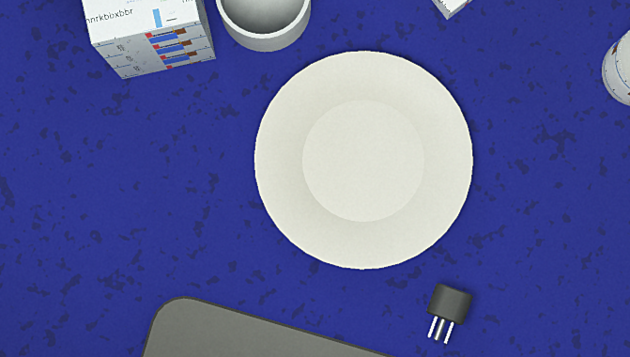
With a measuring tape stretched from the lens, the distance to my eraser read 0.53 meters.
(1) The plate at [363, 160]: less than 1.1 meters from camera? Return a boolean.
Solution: False
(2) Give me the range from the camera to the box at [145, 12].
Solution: Maybe 1.41 meters.
